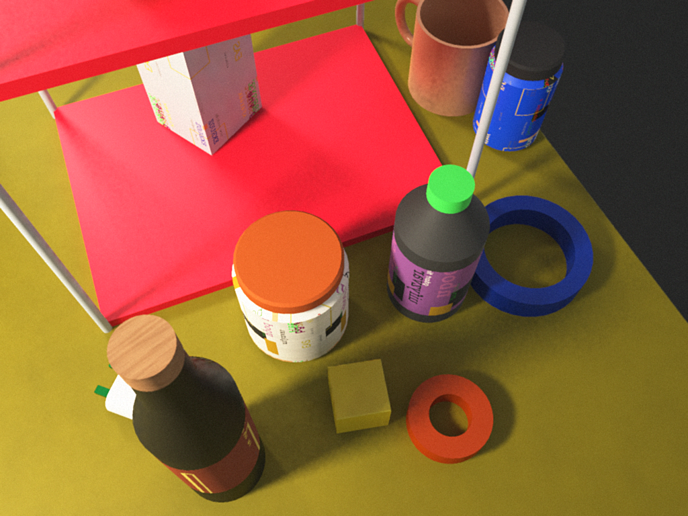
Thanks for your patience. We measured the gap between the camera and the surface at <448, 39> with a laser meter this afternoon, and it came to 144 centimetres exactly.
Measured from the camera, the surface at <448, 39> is 144 centimetres away.
